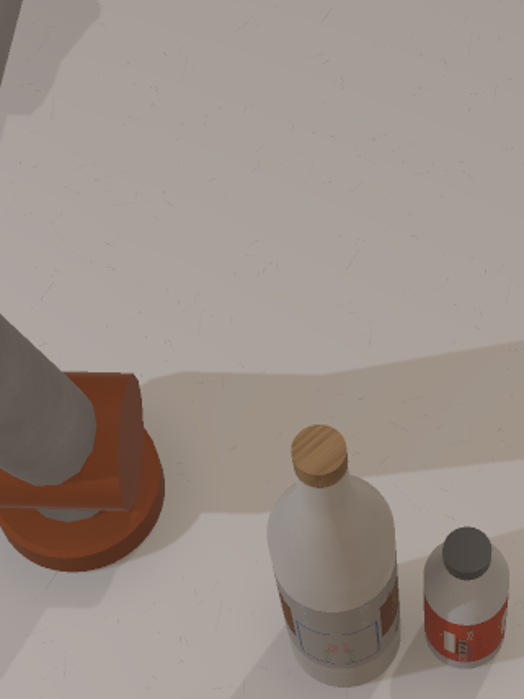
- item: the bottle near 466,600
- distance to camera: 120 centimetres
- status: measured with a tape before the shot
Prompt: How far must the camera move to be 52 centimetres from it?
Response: 68 centimetres

